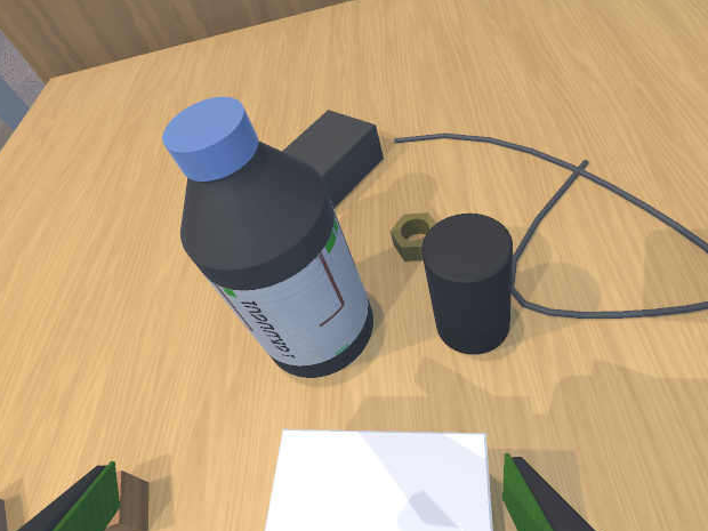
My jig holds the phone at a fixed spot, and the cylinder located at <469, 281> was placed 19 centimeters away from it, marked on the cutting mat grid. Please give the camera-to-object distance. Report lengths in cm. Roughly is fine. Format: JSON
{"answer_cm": 19}

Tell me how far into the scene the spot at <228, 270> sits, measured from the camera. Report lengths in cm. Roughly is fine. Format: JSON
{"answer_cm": 18}

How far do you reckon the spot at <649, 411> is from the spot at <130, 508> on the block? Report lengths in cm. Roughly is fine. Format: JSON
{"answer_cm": 23}

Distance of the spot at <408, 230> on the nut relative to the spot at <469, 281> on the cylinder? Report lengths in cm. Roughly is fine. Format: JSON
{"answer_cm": 11}

